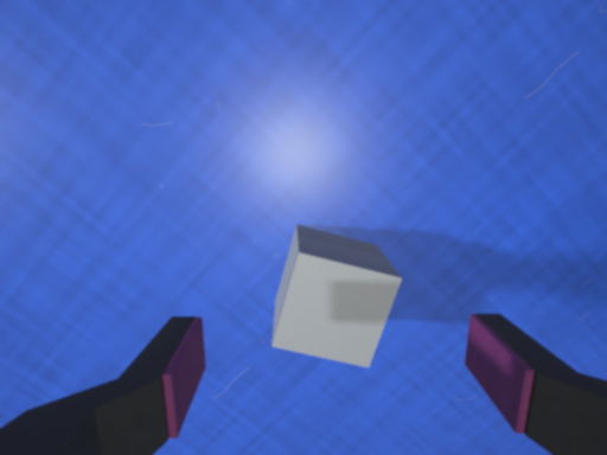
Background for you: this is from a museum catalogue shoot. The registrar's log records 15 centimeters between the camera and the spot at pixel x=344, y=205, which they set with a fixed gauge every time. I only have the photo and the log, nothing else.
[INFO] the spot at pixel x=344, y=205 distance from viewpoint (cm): 15
